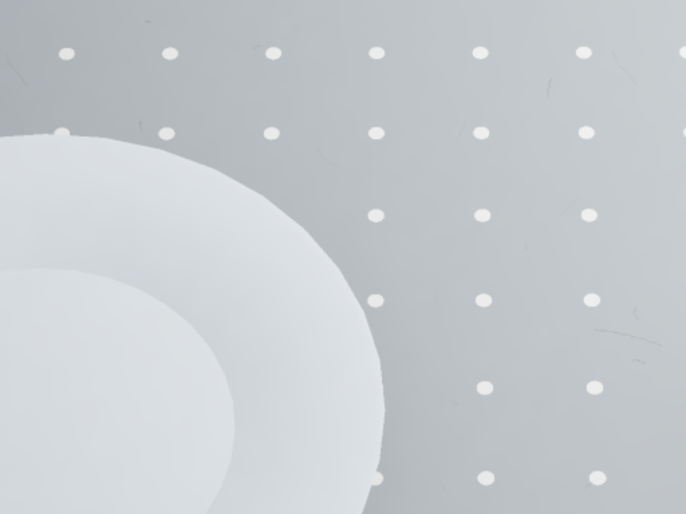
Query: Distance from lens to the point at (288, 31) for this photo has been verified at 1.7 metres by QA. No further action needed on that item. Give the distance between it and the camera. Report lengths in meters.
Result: 1.7 m
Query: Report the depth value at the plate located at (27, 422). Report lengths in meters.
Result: 1.58 m
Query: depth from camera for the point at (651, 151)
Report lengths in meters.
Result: 1.66 m
